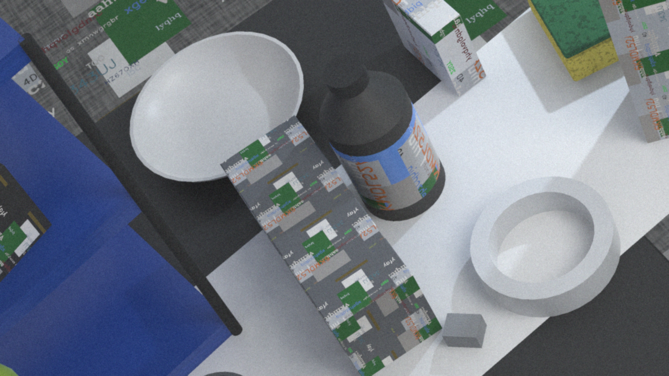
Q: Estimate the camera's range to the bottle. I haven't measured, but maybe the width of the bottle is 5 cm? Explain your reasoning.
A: True span ≈ 6.4 cm
Edges: (337, 156), (417, 116)
Span in the image = √((417 - 337)² + (156 - 116)²) = 89 px
Focal length ≈ 1850 px
Depth = focal length × true span / span in the image = 1850 × 6.4 / 89 = 133.0 cm
